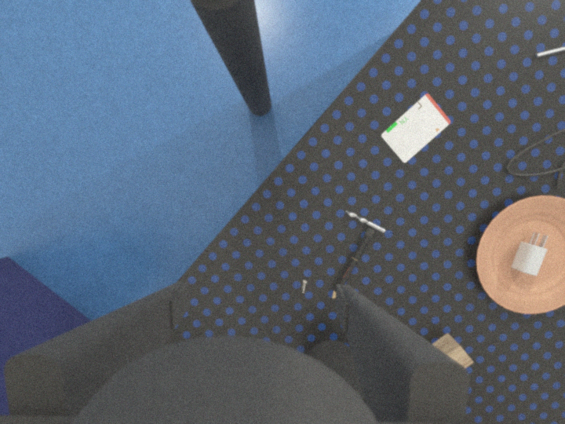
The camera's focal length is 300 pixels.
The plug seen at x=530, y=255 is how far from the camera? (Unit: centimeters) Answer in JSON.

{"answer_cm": 41.8}

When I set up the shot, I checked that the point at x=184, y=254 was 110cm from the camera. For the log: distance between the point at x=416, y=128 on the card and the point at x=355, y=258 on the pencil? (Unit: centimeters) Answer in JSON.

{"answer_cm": 18.9}

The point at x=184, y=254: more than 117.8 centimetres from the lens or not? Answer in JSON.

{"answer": false}

